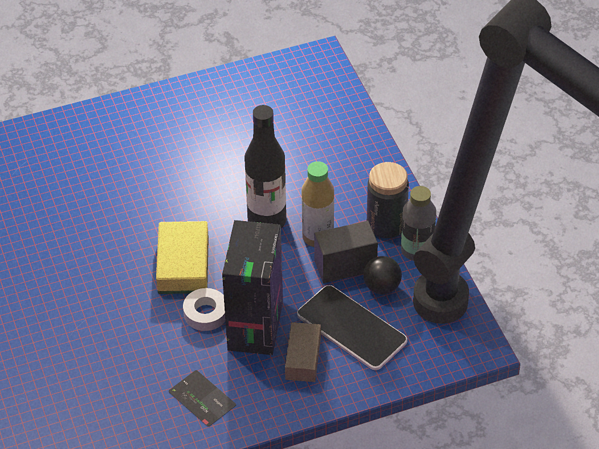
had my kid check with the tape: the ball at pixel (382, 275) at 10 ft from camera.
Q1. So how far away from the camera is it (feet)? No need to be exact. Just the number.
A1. 10

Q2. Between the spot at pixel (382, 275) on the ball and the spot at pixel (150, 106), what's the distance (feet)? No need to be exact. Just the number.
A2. 2

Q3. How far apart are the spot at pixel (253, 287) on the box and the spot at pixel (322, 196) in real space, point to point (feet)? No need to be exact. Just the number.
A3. 1

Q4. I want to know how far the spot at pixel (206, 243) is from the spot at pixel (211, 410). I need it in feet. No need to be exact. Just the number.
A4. 1

